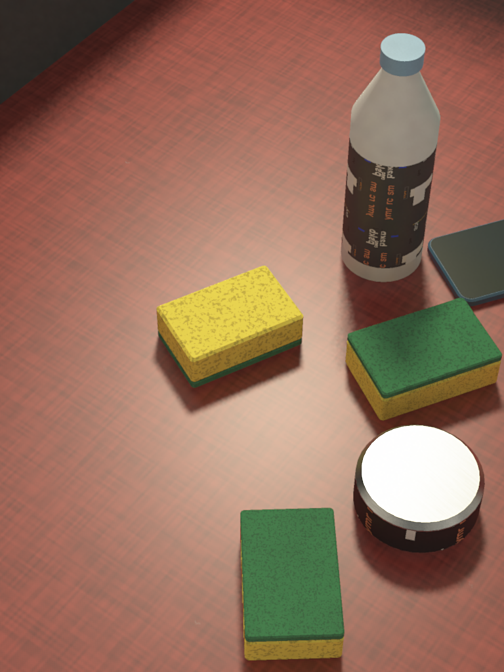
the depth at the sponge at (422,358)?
101.6 cm

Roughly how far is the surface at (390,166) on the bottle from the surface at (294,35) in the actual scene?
33.1 cm

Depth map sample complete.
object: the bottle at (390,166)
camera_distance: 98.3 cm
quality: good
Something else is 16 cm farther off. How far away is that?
114.3 cm

